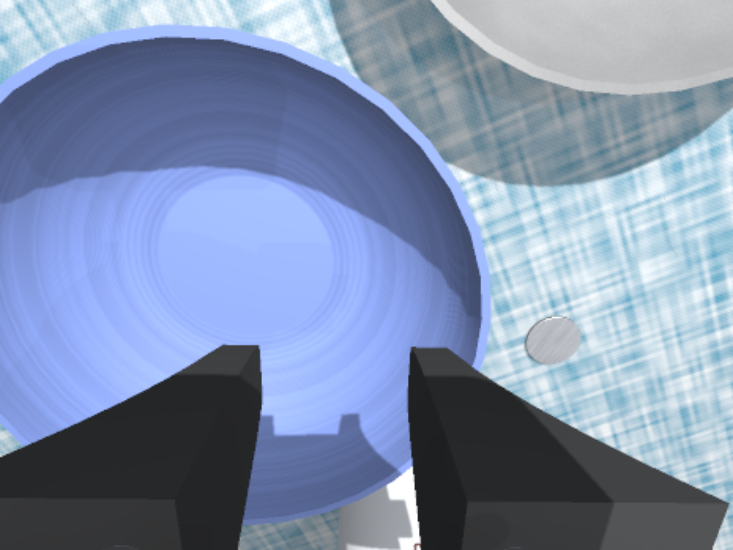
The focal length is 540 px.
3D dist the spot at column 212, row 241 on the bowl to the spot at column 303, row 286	43 millimeters
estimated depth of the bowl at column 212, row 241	224 millimeters
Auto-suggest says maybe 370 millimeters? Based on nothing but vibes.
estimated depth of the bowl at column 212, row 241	224 millimeters
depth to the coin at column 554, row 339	249 millimeters
